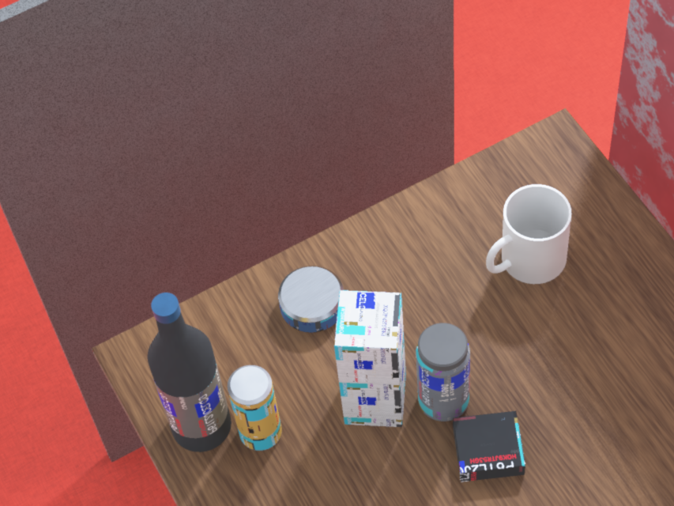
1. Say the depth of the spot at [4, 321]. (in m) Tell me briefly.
The range from the camera to the spot at [4, 321] is 3.24 meters.
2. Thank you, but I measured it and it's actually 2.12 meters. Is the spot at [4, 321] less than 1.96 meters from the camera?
No
